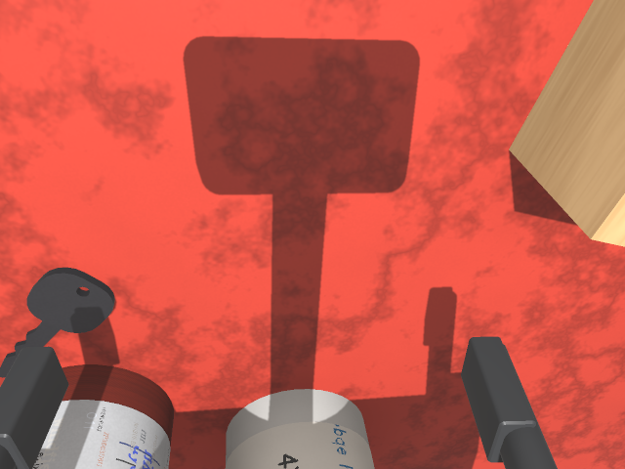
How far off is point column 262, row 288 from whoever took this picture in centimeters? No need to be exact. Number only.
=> 17
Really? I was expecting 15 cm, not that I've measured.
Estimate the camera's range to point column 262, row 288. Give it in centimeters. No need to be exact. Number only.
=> 17
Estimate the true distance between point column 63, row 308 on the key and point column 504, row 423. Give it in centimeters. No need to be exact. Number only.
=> 13
